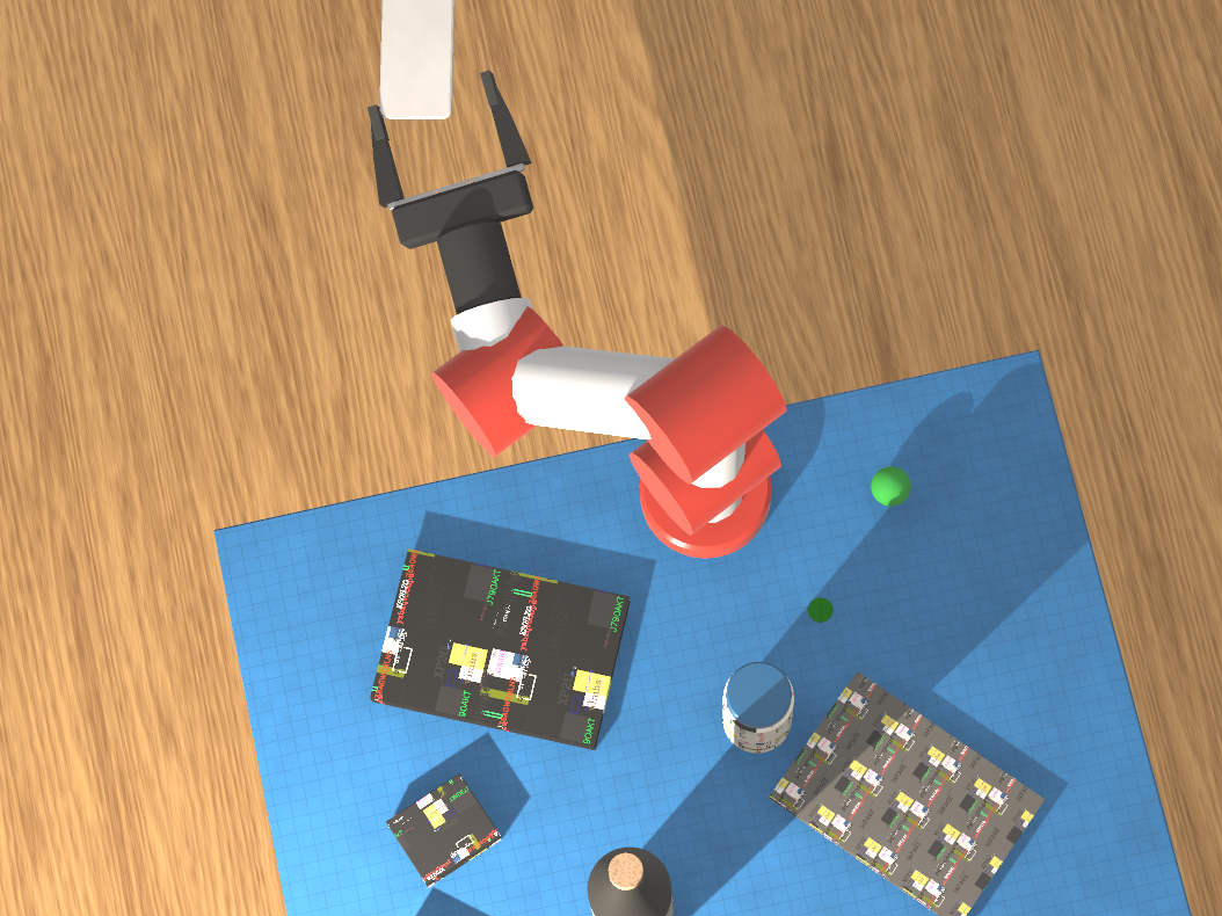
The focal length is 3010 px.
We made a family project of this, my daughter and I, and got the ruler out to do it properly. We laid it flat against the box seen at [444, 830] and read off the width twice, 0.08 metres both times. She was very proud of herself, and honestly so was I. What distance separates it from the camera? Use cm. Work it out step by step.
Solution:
Physical size = 8.0 cm (from the question)
Edge pixels: (407, 854), (481, 806)
Size in the image = sqrt((481 - 407)^2 + (854 - 806)^2) = 88 px
Distance = focal length * physical size / size in the image = 3010 * 8.0 / 88 = 273.6 cm
